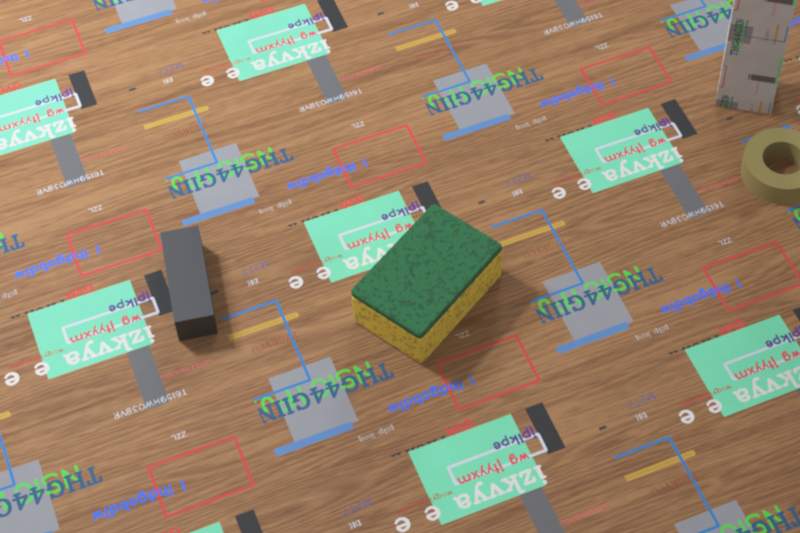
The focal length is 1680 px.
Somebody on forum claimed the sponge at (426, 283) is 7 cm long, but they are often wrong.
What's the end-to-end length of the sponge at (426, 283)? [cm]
10.5 cm
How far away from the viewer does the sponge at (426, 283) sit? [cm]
119.2 cm
